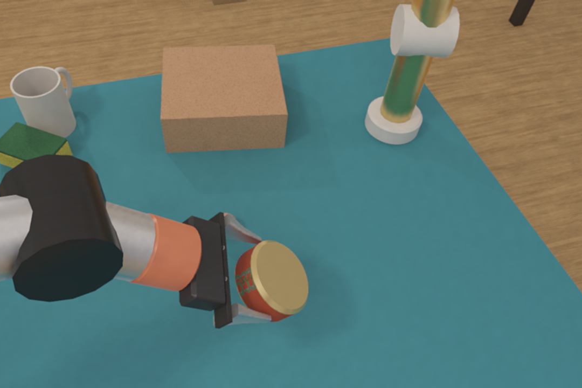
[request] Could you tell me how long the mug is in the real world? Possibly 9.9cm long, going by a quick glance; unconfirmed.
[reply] About 10.5cm.
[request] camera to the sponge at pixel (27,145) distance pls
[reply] Roughly 78.1cm from the viewpoint.
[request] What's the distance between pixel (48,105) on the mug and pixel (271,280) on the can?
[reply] About 49.3cm.
